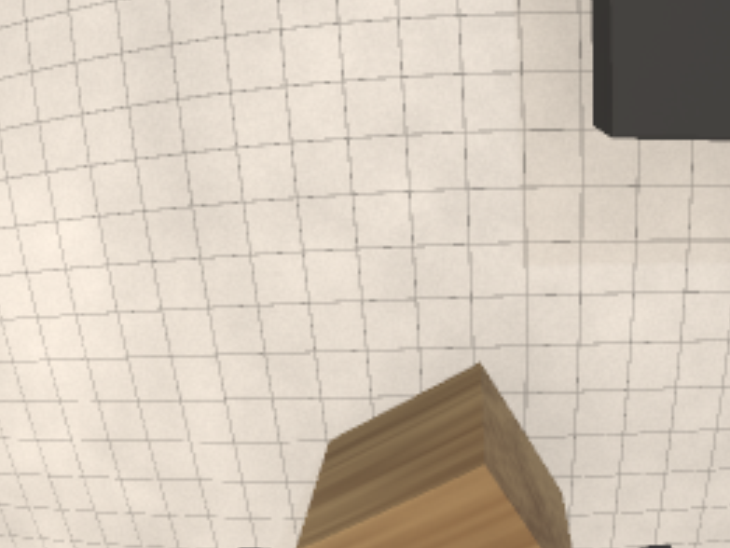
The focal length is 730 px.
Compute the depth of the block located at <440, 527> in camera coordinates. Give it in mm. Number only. 122
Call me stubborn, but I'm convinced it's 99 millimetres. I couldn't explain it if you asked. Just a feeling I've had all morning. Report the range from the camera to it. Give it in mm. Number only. 122
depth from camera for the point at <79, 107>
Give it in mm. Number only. 148
